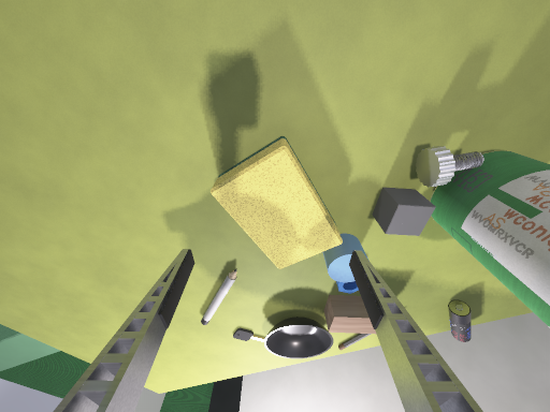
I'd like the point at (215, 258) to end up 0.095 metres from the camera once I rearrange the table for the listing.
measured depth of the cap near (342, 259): 0.187 metres
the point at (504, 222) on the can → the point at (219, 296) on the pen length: 0.255 metres
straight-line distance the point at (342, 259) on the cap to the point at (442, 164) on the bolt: 0.103 metres
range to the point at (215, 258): 0.227 metres
